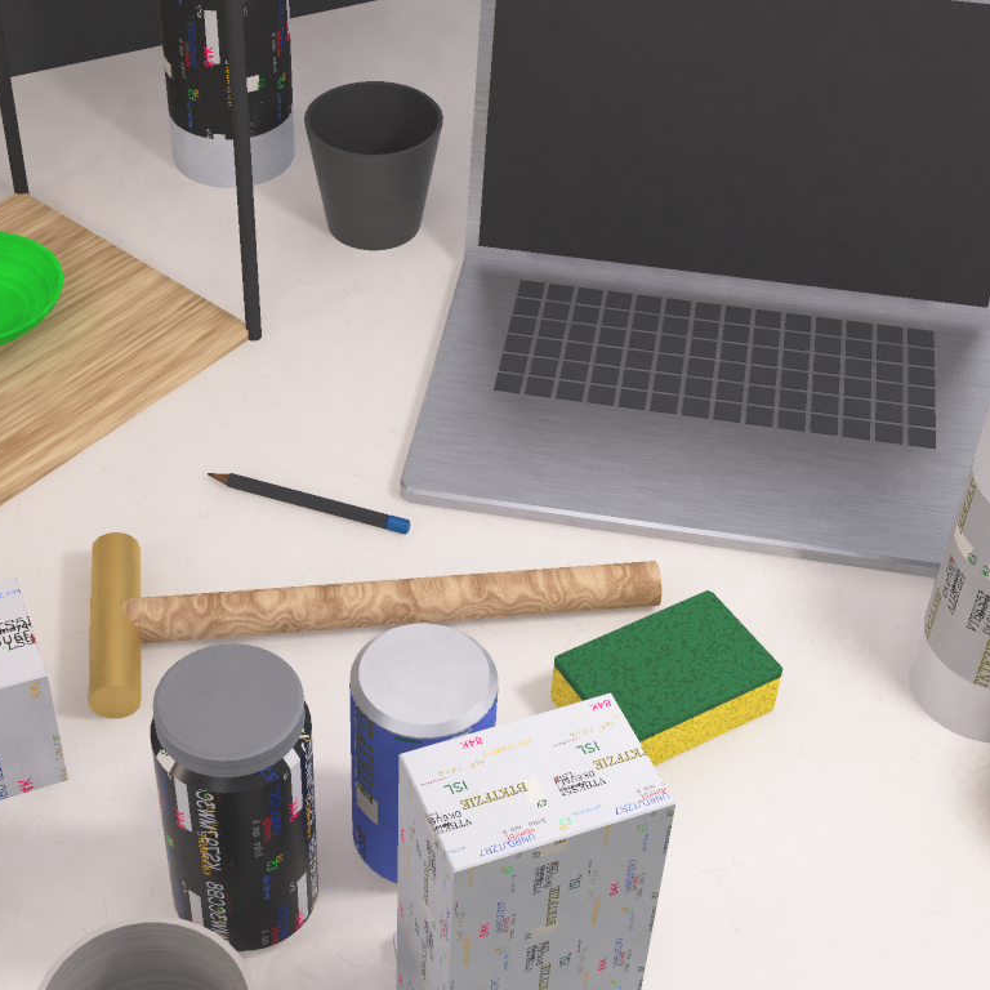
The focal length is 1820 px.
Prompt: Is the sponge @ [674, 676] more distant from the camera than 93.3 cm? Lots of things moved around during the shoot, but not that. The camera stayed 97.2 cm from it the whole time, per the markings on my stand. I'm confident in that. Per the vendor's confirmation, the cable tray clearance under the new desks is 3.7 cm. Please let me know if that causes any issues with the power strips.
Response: Yep.

